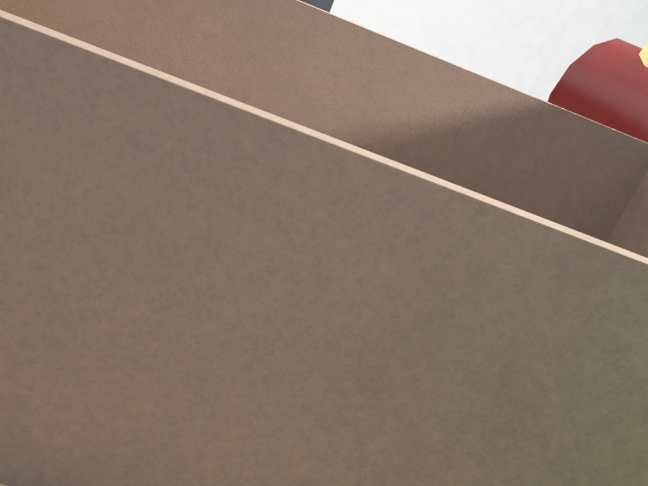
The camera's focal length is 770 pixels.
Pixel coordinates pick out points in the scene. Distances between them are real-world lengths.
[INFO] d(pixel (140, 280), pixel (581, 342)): 11 centimetres
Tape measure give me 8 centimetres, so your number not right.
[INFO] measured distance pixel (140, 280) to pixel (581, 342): 8 centimetres
